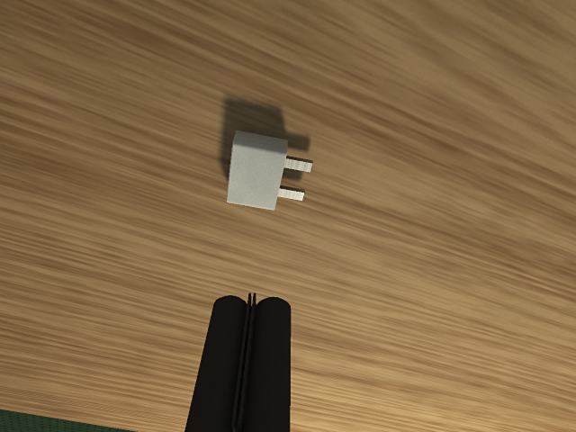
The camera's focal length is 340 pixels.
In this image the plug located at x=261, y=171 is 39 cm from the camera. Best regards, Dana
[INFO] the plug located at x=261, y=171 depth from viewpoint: 39 cm
